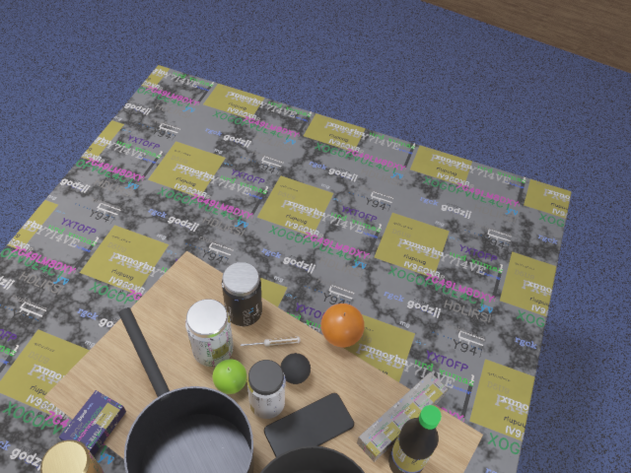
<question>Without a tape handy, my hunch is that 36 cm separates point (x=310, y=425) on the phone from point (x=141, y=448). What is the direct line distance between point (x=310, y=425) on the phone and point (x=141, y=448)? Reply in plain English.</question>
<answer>Around 29.1 cm, point to point.</answer>
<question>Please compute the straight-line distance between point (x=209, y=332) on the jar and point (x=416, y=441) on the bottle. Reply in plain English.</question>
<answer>That's roughly 38.9 cm.</answer>
